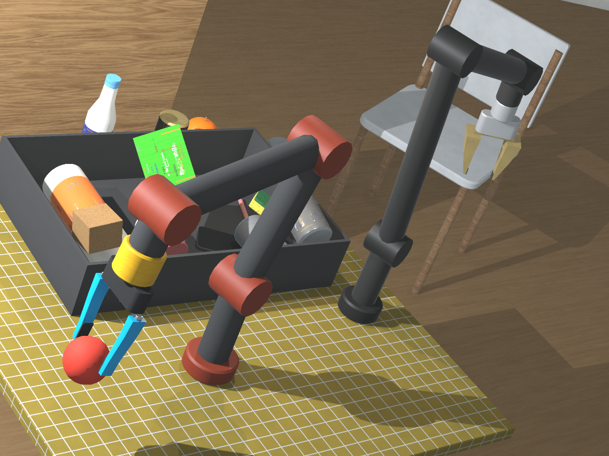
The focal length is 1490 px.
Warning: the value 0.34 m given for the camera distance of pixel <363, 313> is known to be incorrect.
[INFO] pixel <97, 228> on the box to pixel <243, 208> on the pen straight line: 0.53 m
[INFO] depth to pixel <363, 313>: 2.99 m
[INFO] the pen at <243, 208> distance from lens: 3.19 m
